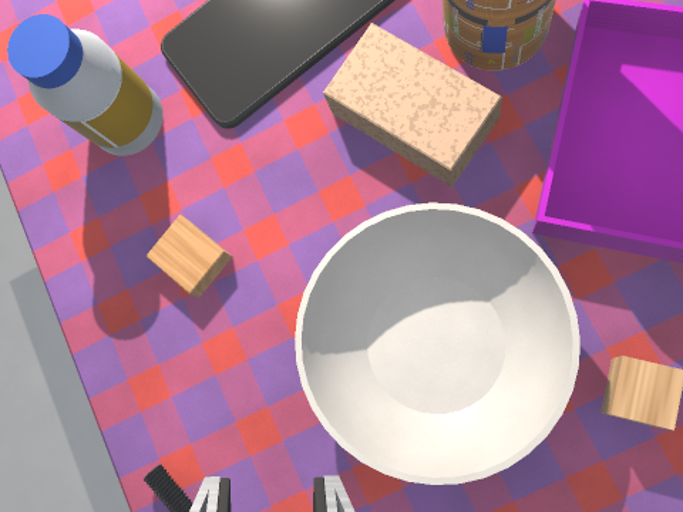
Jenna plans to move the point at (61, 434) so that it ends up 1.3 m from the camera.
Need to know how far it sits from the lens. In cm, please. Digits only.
135.1
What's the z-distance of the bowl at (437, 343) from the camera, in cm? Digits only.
38.7
